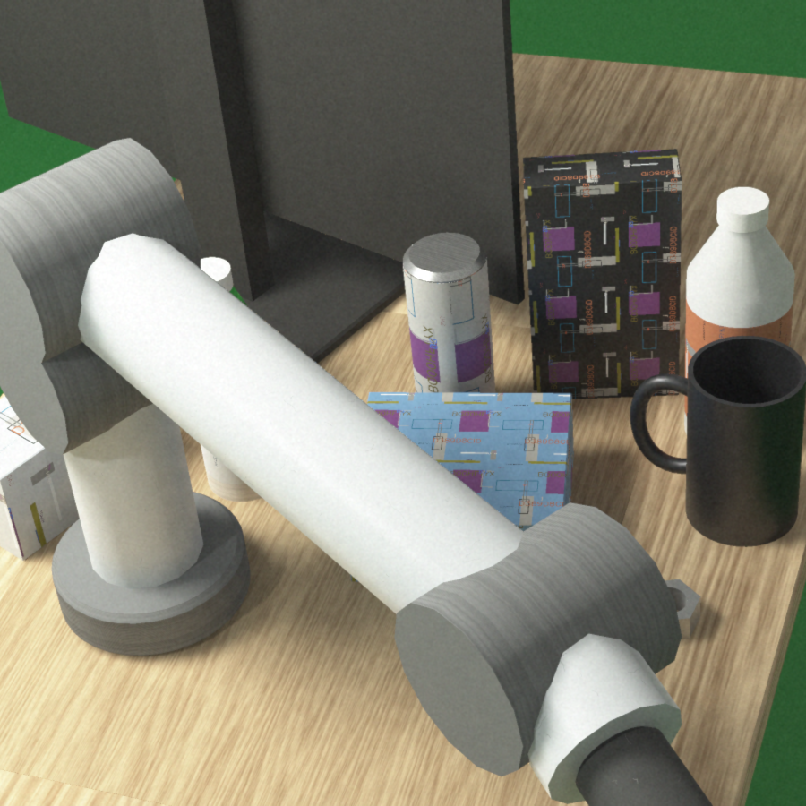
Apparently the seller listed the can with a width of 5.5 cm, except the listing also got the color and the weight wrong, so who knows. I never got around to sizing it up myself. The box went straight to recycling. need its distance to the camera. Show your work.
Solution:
Physical size ≈ 5.2 cm
Edge pixels: (408, 316), (489, 311)
Apparent size = √((489 - 408)² + (316 - 311)²) = 81 px
Focal length ≈ 1830 px
Depth = focal length × physical size / apparent size = 1830 × 5.2 / 81 = 117.5 cm
